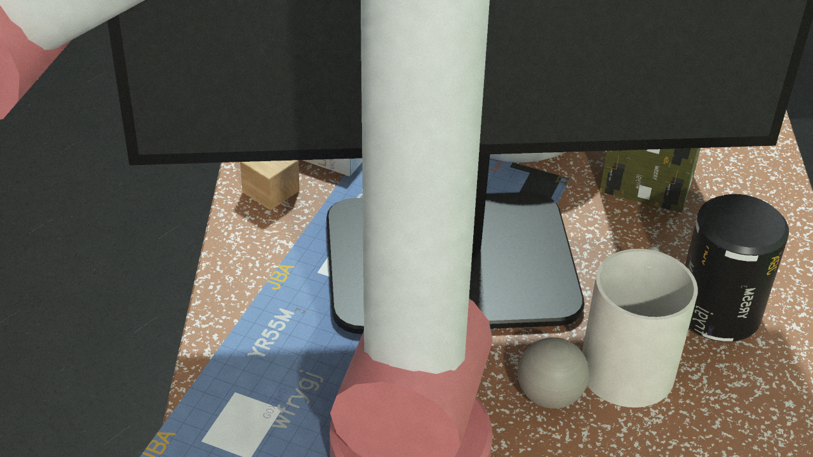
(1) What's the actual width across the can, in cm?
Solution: 7.3 centimetres
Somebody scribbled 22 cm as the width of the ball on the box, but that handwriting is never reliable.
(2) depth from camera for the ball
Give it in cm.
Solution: 96.8 centimetres
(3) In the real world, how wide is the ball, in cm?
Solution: 5.5 centimetres
